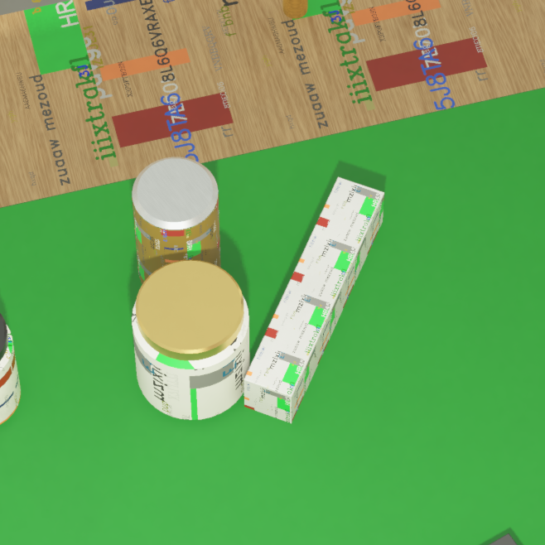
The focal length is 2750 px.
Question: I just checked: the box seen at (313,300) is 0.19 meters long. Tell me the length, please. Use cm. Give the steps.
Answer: Real size ≈ 19.0 cm (given)
Answer: 19.0 cm
